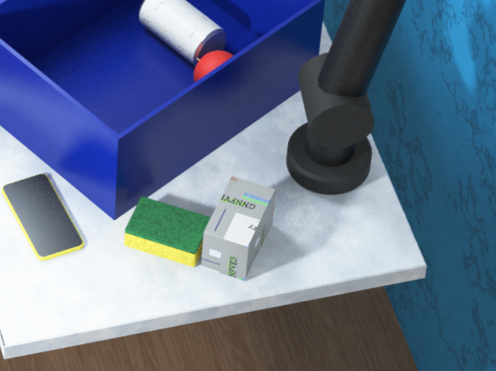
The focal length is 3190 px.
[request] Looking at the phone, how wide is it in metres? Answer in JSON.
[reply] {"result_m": 0.07}
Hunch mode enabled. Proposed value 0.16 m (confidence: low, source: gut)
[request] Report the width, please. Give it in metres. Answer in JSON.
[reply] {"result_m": 0.07}
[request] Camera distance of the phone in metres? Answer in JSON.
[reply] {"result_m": 4.4}
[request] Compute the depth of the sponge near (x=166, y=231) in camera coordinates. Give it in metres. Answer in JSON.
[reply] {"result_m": 4.35}
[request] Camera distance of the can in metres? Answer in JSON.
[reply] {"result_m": 4.58}
